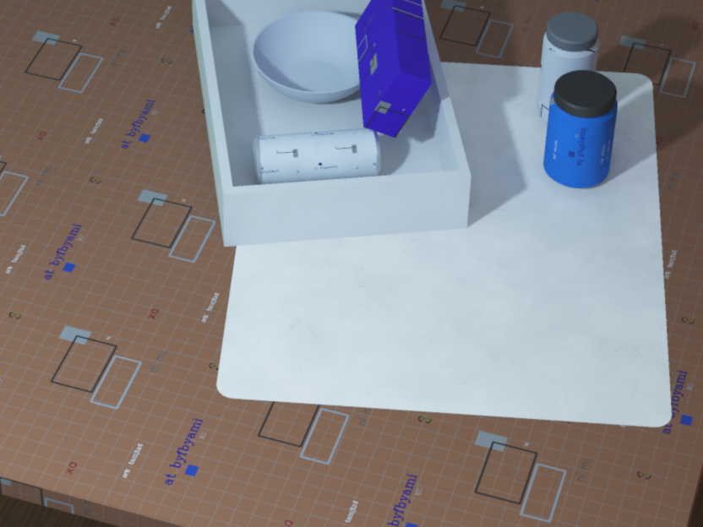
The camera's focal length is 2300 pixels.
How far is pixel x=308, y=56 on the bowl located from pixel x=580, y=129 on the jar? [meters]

0.37 m

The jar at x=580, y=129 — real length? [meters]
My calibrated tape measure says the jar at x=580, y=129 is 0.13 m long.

0.13 m

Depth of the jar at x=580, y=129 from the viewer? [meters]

2.45 m

